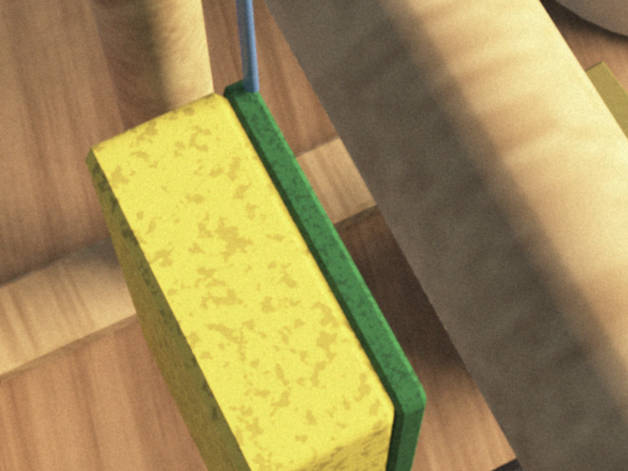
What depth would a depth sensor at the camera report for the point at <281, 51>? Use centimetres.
56.7
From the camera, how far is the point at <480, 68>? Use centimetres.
15.7
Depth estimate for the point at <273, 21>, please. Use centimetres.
57.2
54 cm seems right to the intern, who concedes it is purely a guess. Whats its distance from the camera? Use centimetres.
57.2
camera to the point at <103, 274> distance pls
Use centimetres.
52
